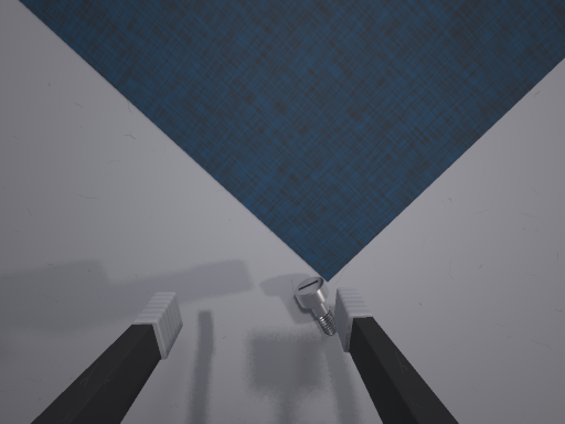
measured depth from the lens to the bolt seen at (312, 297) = 139 mm
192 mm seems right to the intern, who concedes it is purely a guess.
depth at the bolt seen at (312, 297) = 139 mm
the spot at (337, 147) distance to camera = 146 mm
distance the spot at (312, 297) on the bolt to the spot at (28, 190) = 228 mm
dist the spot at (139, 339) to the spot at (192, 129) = 126 mm
